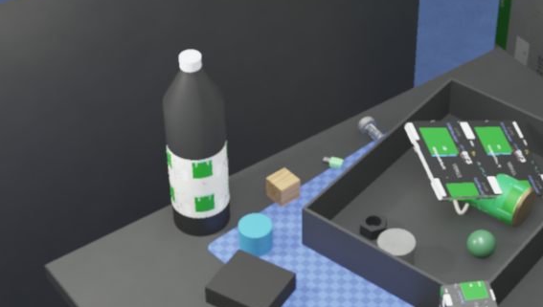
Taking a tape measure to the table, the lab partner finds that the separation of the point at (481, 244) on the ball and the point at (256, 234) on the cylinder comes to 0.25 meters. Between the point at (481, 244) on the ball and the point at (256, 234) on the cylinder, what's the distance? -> 0.25 meters
